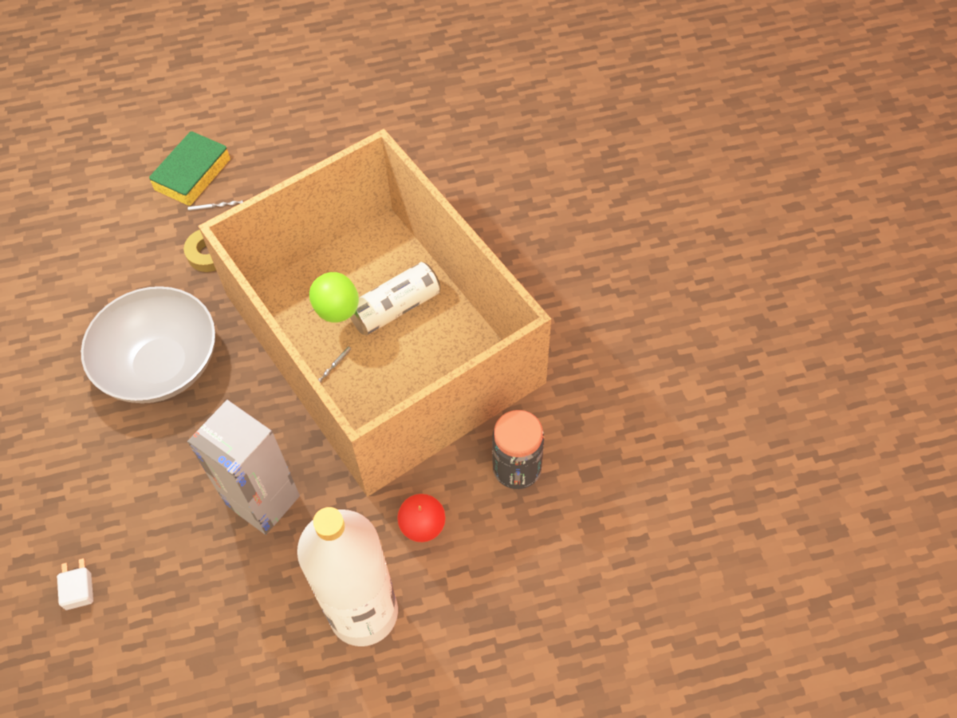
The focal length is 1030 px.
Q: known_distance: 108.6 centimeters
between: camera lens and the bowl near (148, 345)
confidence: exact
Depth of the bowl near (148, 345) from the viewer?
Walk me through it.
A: Depth ≈ 108.6 cm (from the question)
Answer: 108.6 cm
